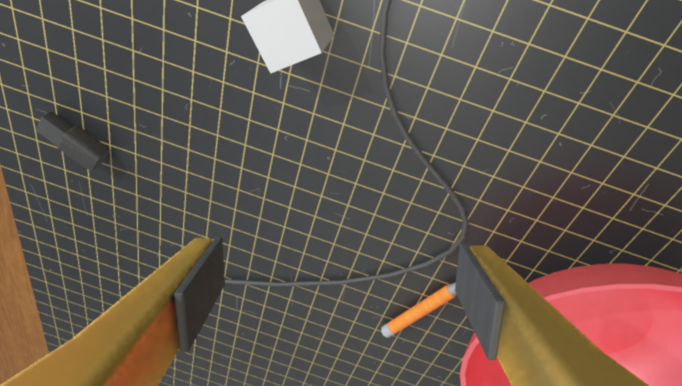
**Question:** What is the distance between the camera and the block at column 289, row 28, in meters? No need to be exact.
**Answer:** I'd estimate 0.2 m.

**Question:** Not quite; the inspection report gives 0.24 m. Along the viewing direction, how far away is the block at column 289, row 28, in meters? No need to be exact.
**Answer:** The depth is 0.24 m.

